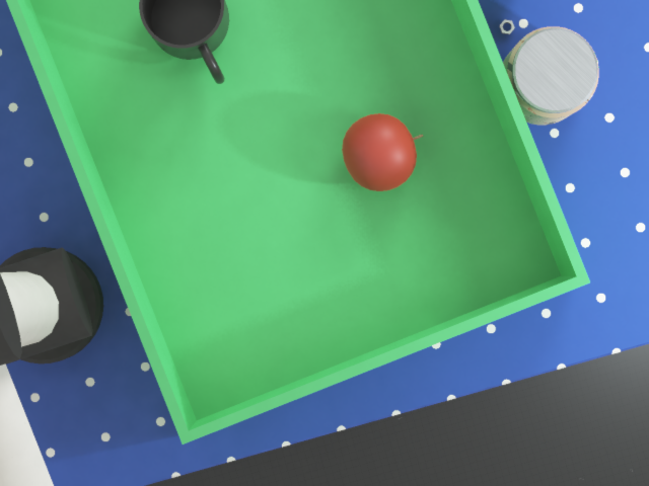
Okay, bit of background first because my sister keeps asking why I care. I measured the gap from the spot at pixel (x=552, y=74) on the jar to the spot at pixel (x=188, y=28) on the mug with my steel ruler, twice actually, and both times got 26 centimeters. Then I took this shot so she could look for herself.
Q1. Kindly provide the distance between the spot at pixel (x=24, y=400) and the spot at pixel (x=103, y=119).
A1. It comes to 20 centimeters.

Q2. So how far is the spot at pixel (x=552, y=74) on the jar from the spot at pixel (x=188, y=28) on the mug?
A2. I get 26 centimeters.

